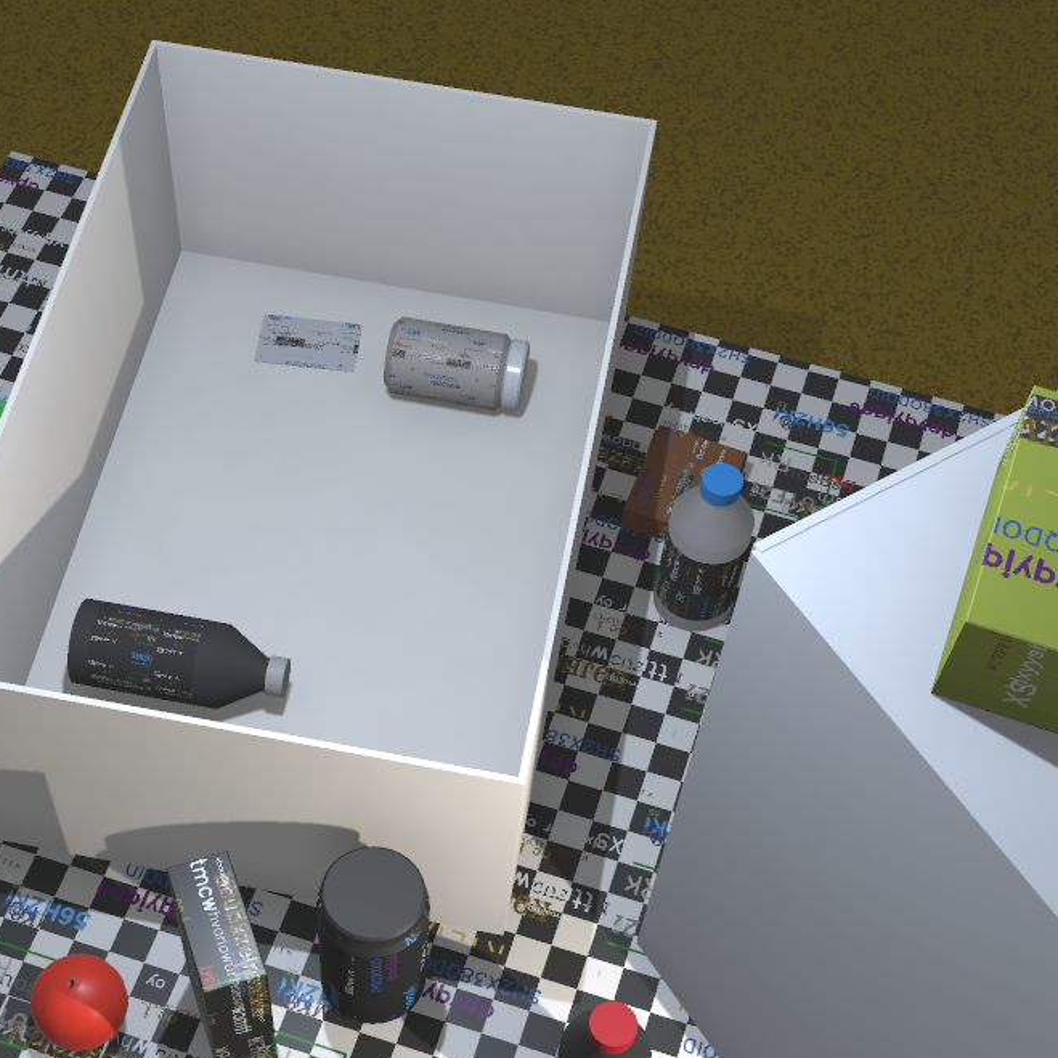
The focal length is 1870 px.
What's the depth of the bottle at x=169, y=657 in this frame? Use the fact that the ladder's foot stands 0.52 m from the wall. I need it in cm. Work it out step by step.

Physical size ≈ 6.3 cm
Edge pixels: (171, 701), (186, 617)
Apparent size = √((186 − 171)² + (701 − 617)²) = 85 px
Distance = focal length × physical size / apparent size = 1870 × 6.3 / 85 = 138.6 cm
